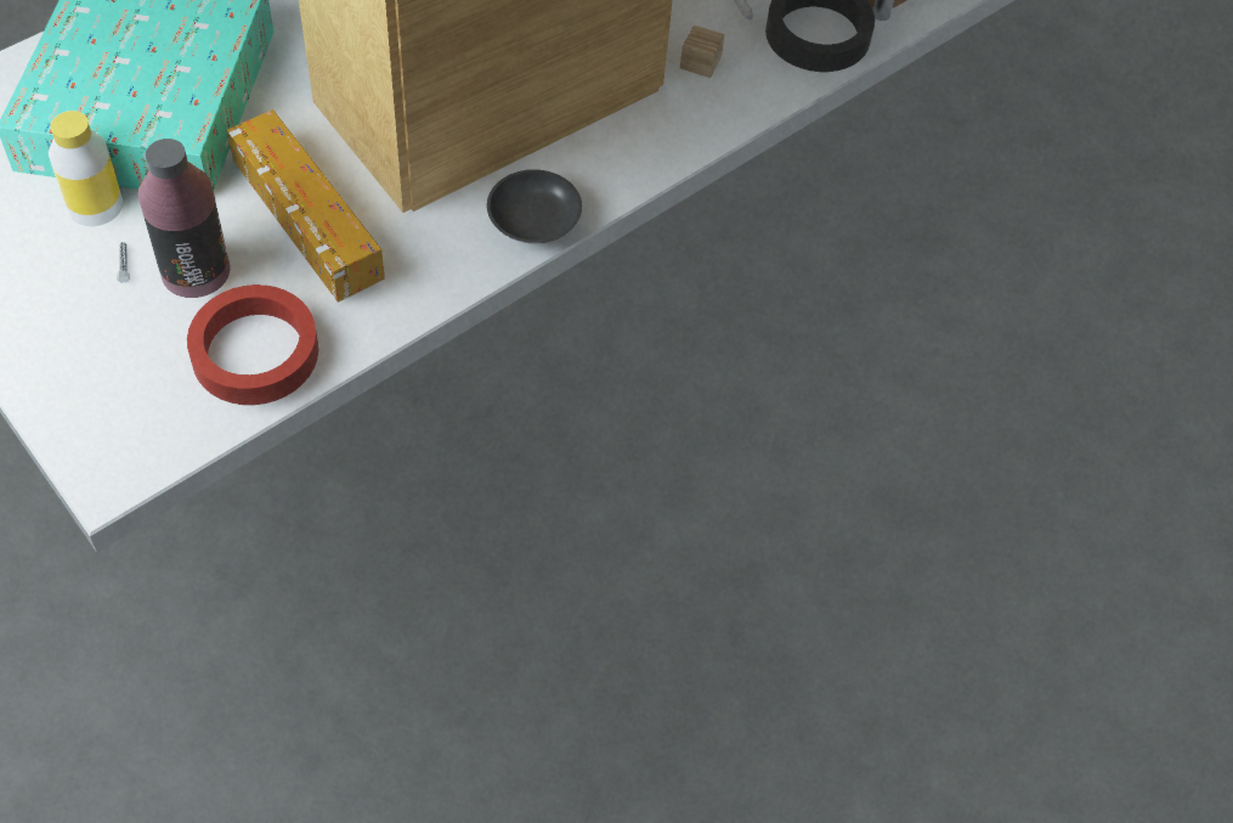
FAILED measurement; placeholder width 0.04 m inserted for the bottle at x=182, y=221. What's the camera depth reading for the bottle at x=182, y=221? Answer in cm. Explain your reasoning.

Physical span ≈ 5.6 cm
Opposite edges: (145, 227), (216, 209)
Span in the image = √((216 − 145)² + (227 − 209)²) = 73 px
Focal length ≈ 1620 px
Distance from the camera = focal length × physical span ÷ span in the image = 1620 × 5.6 ÷ 73 = 124.3 cm
